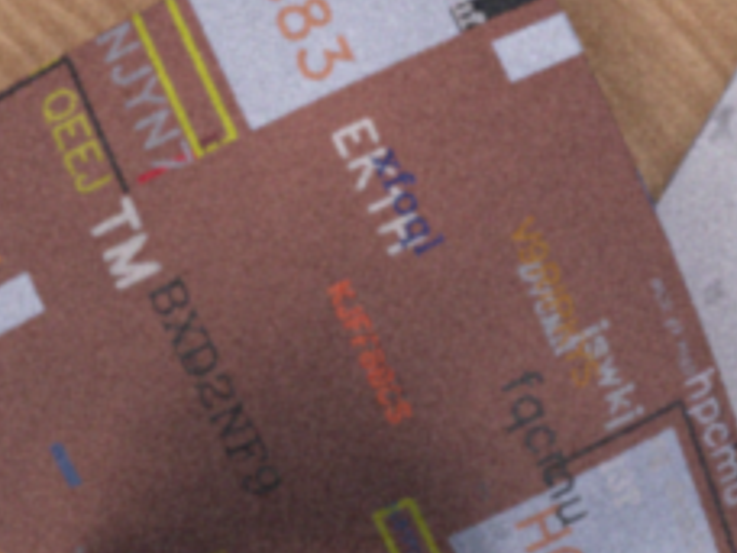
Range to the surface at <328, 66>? 5.1 inches
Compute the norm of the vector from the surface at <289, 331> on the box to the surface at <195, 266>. 0.7 inches
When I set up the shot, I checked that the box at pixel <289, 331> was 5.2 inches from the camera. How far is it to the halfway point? 2.6 inches
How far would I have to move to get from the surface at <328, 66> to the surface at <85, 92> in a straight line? 1.6 inches
